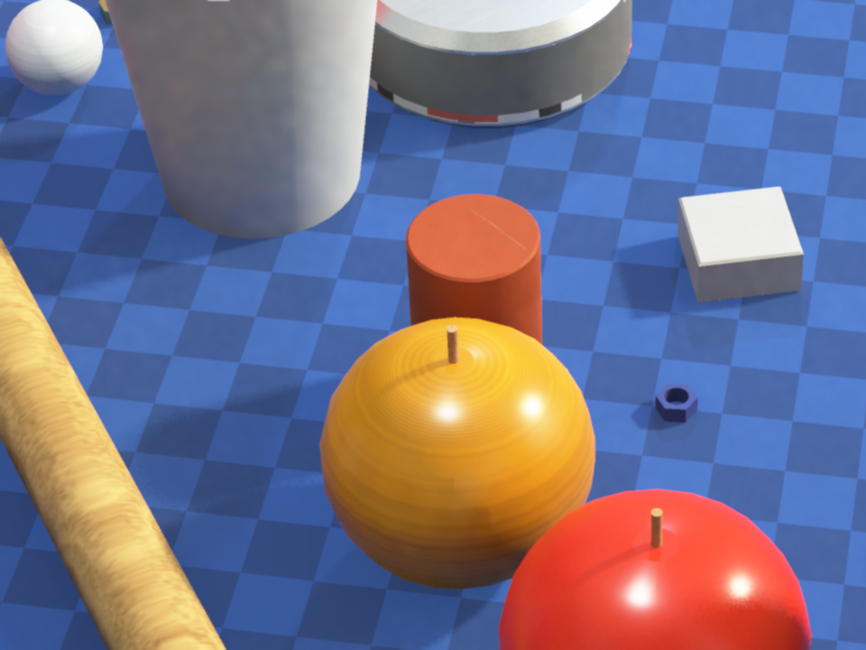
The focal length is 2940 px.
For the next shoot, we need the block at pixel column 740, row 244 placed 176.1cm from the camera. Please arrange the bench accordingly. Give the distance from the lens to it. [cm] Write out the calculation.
Real size ~ 3.1 cm
Opposite edges: (683, 250), (797, 237)
Apparent size = sqrt((797 - 683)**2 + (250 - 237)**2) = 115 px
Distance = focal length * real size / apparent size = 2940 * 3.1 / 115 = 79.3 cm
